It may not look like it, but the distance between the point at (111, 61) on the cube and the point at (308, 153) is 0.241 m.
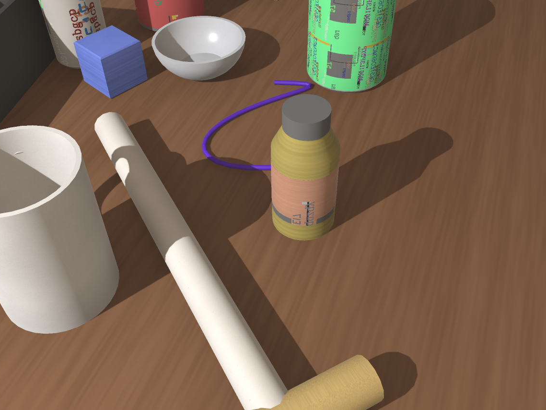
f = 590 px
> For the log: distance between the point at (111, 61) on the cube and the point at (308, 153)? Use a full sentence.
The 3D distance between the point at (111, 61) on the cube and the point at (308, 153) comes to 0.241 m.
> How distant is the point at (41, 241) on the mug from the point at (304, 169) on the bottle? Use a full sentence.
Measured in 3D, the distance from the point at (304, 169) on the bottle to the point at (41, 241) on the mug is 0.156 m.
